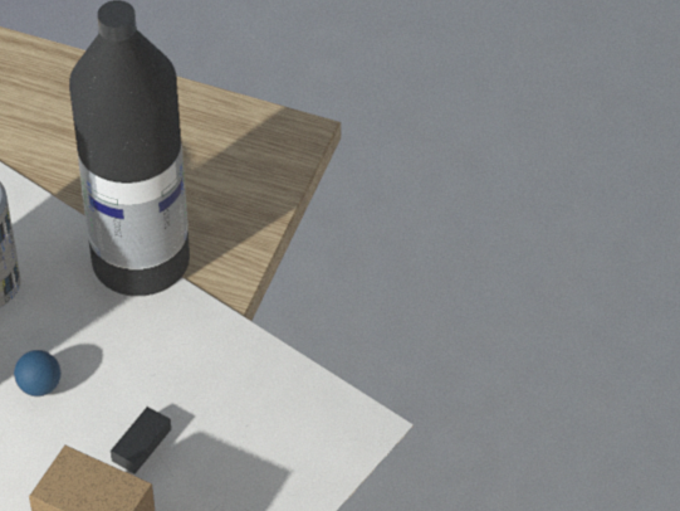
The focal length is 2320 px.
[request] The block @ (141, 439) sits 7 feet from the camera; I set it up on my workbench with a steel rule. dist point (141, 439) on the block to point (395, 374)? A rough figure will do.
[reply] around 4 feet
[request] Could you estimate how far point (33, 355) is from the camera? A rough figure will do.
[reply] around 7 feet
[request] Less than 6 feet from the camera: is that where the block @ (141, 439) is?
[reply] no
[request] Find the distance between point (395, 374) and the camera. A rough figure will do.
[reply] around 11 feet
